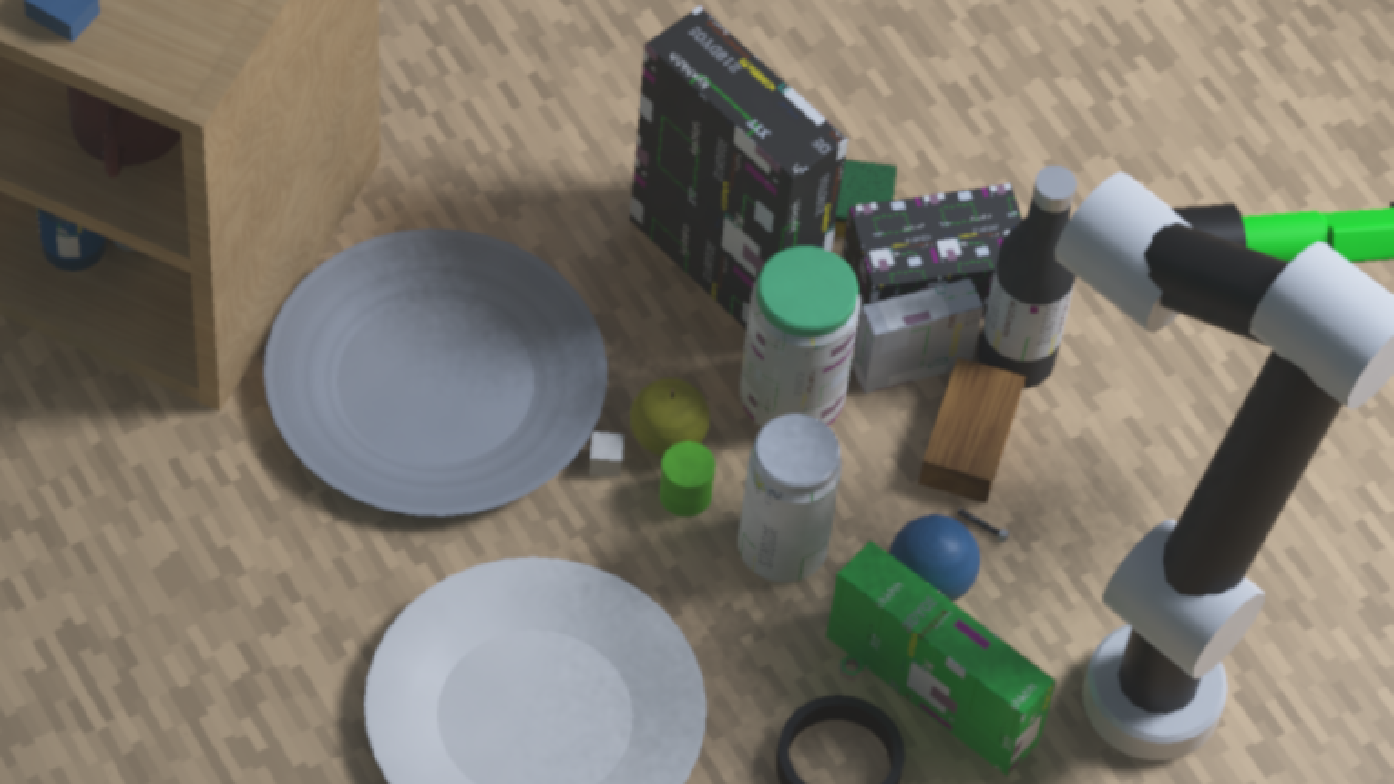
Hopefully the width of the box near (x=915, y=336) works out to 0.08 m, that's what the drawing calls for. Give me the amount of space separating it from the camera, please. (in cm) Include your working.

True size ≈ 9.8 cm
Edge pixels: (854, 352), (980, 319)
Size in pixels = √((980 - 854)² + (352 - 319)²) = 130 px
Focal length ≈ 4280 px
Depth = focal length · true size / size in pixels = 4280 · 9.8 / 130 = 322.6 cm
